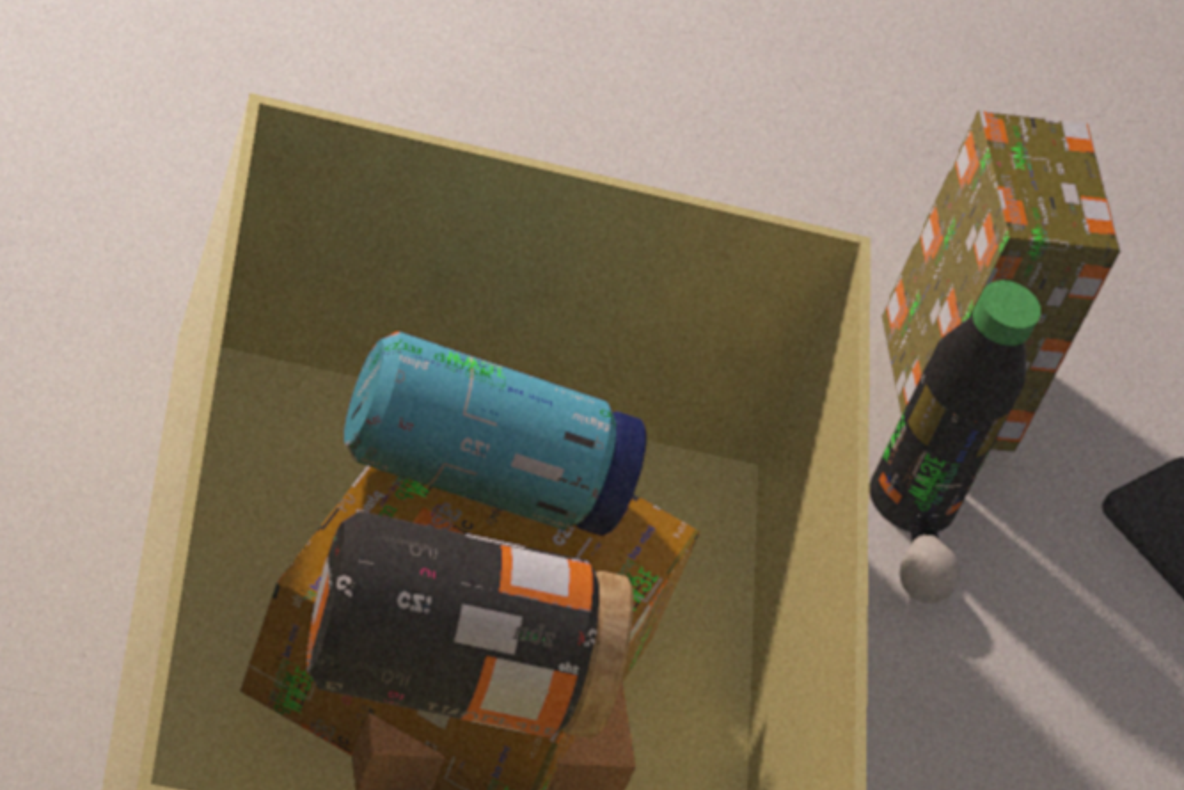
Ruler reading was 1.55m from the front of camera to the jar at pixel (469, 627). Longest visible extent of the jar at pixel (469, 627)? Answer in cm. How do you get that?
Distance = 155.0 cm, as given
Edges: (318, 596), (626, 660)
Size in the image = √((626 - 318)² + (660 - 596)²) = 315 px
Focal length ≈ 4070 px
Actual size = distance · size in the image / focal length = 155.0 · 315 / 4070 = 12.0 cm
